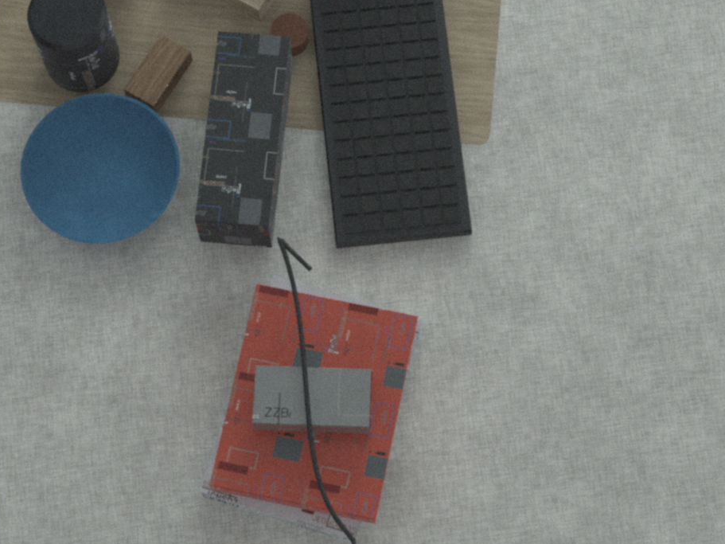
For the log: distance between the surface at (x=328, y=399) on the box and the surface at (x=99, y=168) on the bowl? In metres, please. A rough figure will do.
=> ~0.3 m
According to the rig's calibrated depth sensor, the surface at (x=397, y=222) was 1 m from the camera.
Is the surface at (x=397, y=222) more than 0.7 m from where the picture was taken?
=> yes
